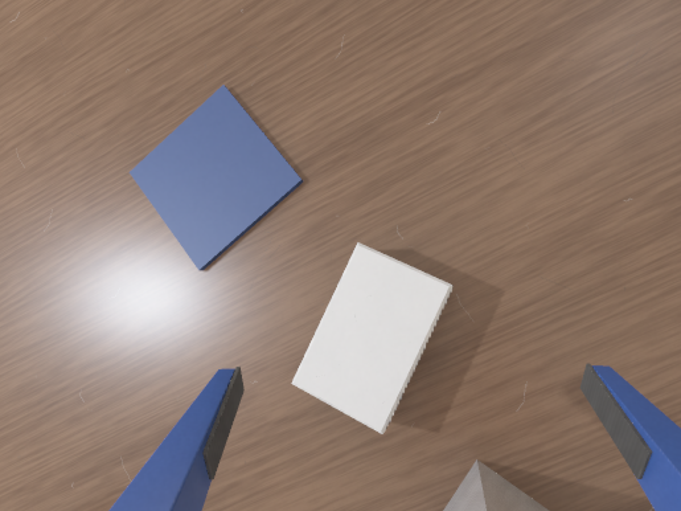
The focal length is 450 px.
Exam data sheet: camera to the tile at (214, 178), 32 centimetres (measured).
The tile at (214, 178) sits 32 centimetres from the camera.
